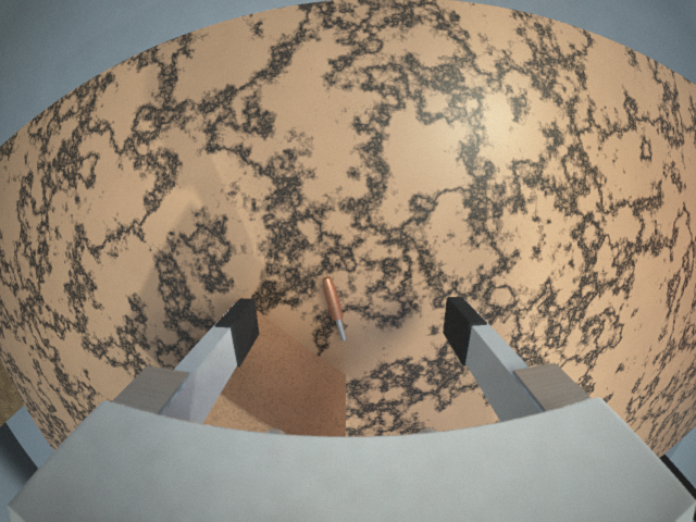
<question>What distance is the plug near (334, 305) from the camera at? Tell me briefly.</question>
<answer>Maybe 19.2 cm.</answer>
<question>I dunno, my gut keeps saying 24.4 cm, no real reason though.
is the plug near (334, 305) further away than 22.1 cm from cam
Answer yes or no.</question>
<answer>No</answer>
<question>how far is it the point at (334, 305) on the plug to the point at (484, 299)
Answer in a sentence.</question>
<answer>It's about 10.8 cm.</answer>
